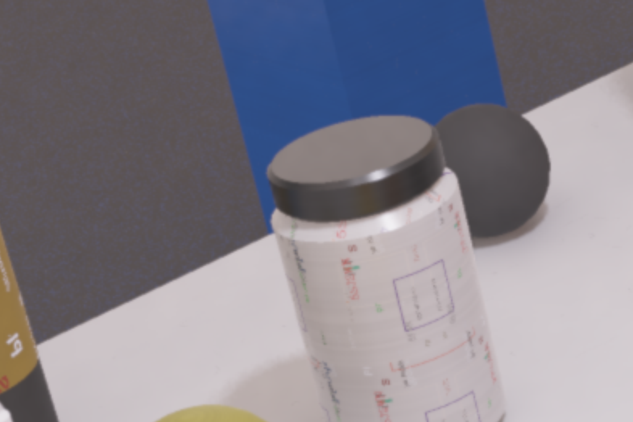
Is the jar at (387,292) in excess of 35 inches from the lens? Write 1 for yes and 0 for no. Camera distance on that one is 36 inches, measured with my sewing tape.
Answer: 1
